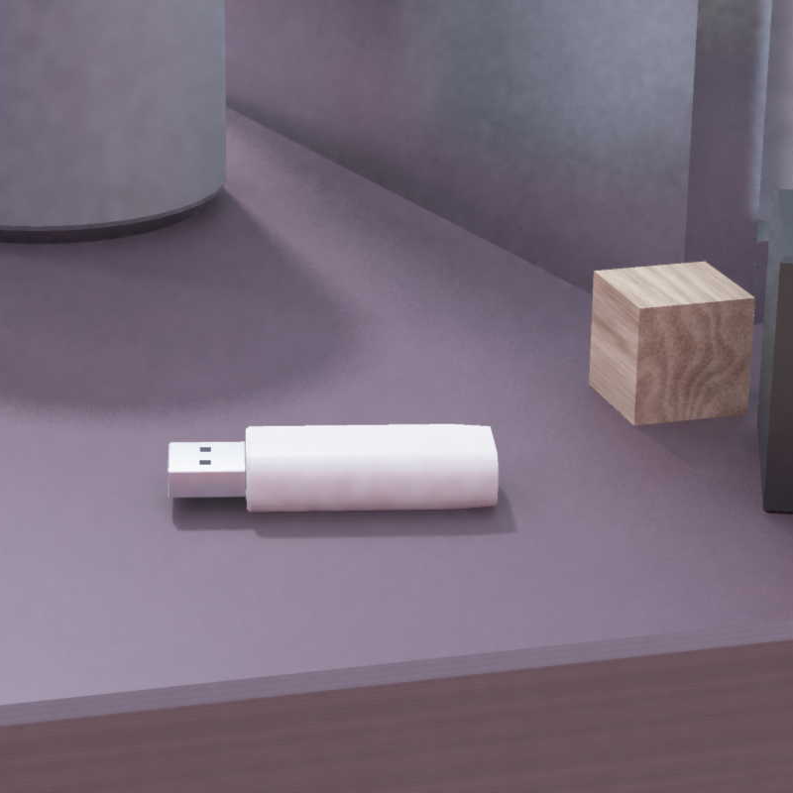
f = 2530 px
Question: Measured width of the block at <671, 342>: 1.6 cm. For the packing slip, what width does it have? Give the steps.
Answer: Actual size ≈ 1.6 cm, as given
So the width is 1.6 cm.
